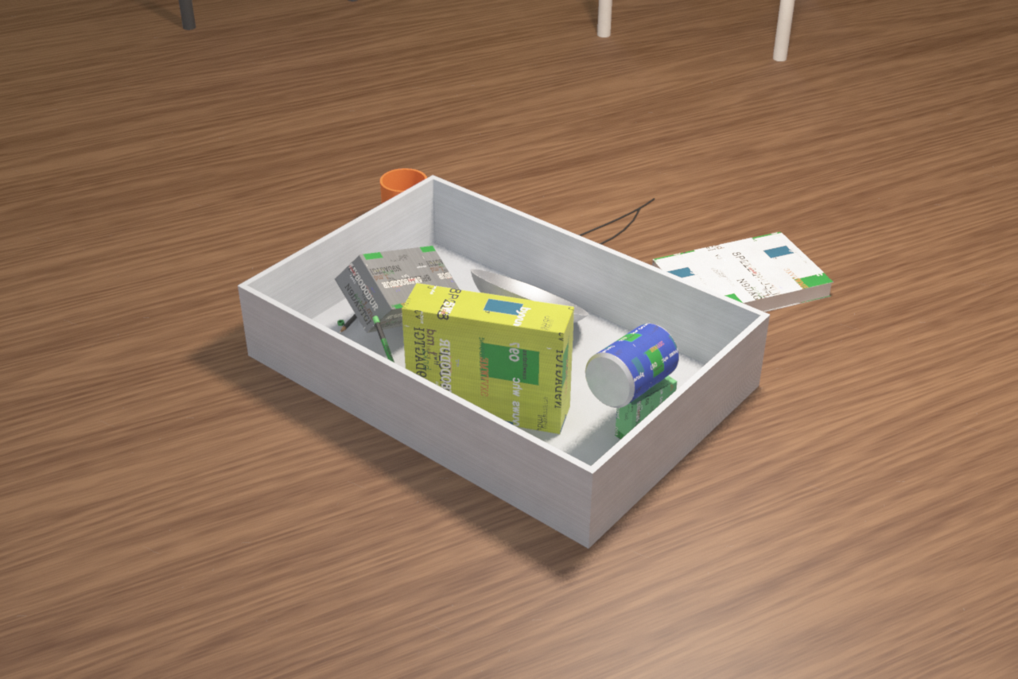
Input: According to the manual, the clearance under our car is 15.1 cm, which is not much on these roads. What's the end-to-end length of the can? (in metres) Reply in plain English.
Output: It's about 0.12m long.
